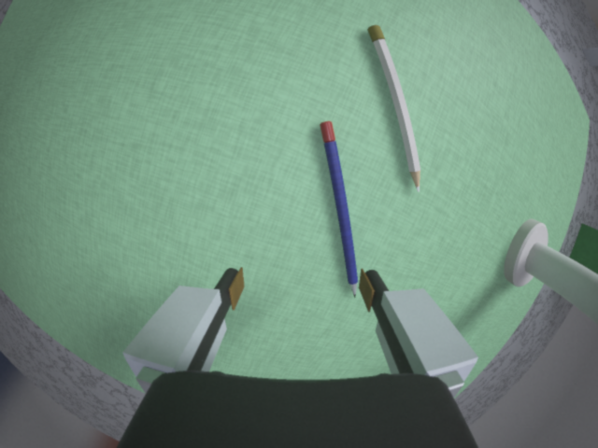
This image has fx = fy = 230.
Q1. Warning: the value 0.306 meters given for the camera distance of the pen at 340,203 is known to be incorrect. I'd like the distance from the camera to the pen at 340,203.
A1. 0.159 meters.

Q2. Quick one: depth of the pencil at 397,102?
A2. 0.139 meters.

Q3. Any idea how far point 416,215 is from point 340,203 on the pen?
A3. 0.07 meters.

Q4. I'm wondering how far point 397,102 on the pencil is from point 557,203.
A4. 0.327 meters.

